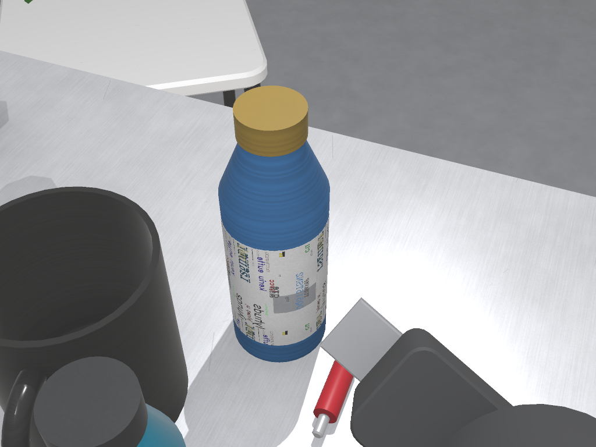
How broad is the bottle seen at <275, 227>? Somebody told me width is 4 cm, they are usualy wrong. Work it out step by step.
Distance from the camera: about 31.9 cm
Opposite edges: (222, 224), (328, 224)
Size in the image = 328 - 222 = 106 px
Focal length: about 720 px
Physical size = distance from the camera * size in the image / focal length = 31.9 * 106 / 720 = 4.7 cm
